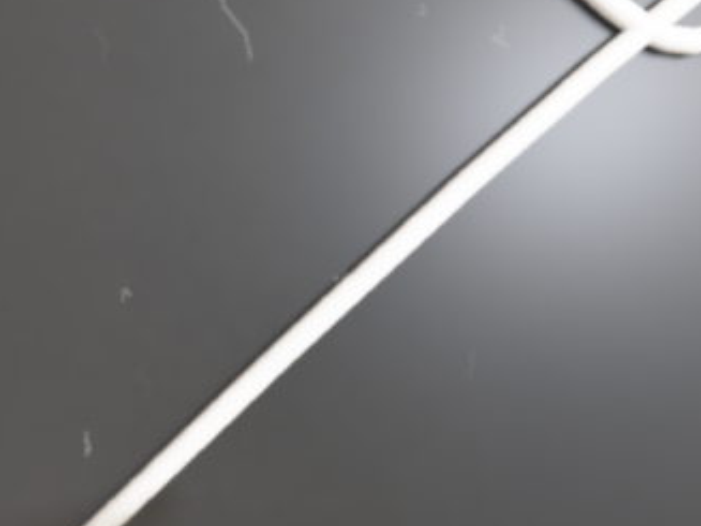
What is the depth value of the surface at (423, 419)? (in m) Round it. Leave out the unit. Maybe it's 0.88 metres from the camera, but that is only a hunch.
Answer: 0.19
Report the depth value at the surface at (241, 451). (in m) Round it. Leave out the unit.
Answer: 0.18
